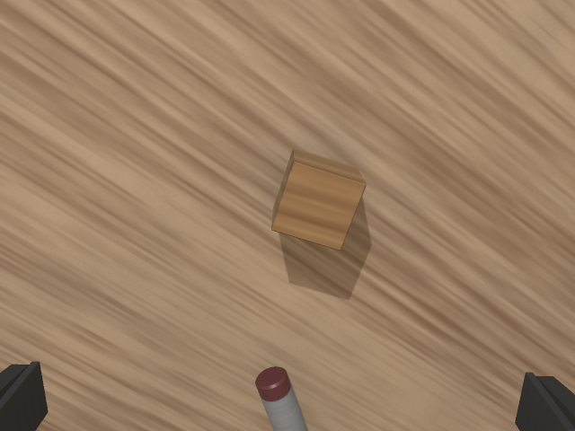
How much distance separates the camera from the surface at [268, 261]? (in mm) approx. 219mm
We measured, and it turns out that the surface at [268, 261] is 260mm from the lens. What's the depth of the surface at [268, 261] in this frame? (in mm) 260mm
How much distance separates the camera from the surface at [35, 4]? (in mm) approx. 218mm
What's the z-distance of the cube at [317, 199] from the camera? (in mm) approx. 214mm
